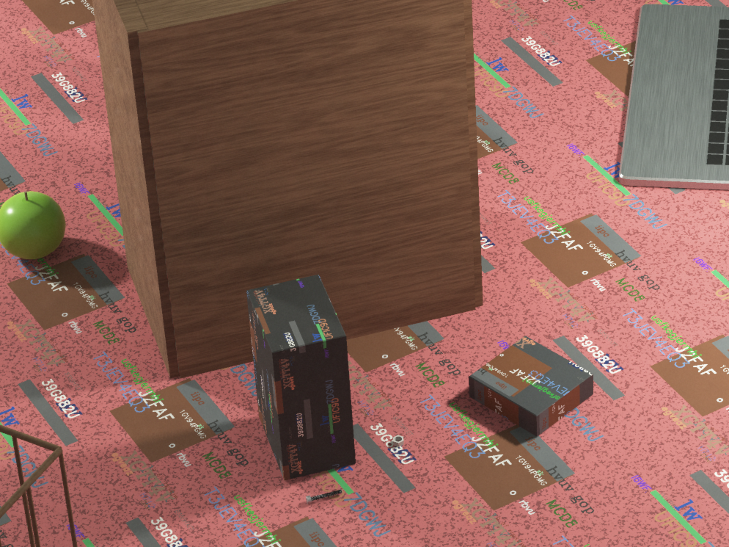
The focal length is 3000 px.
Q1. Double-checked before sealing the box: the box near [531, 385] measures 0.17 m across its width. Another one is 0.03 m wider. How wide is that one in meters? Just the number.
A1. 0.2

